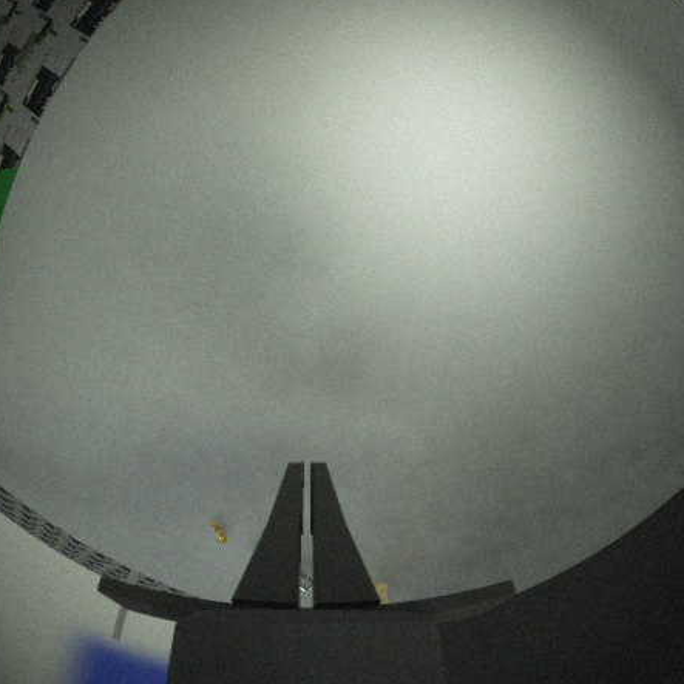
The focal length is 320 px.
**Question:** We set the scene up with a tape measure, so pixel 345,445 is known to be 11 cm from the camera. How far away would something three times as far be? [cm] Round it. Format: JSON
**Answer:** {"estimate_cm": 33}

